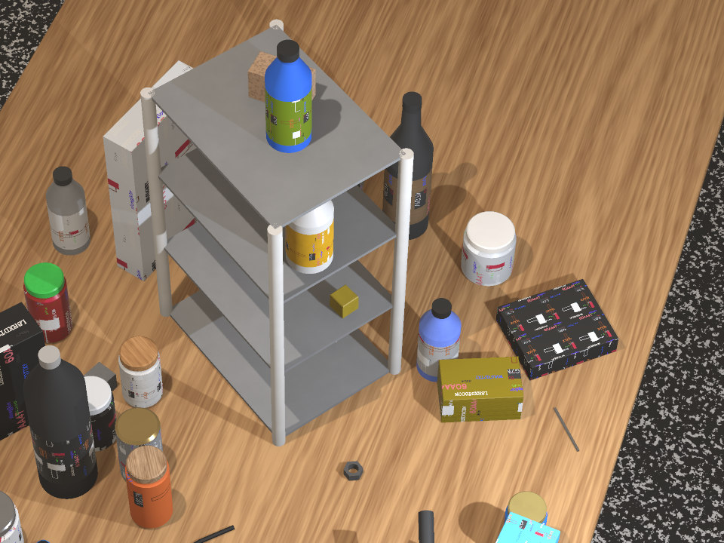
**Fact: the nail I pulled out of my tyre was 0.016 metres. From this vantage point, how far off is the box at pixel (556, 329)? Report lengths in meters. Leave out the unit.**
3.4

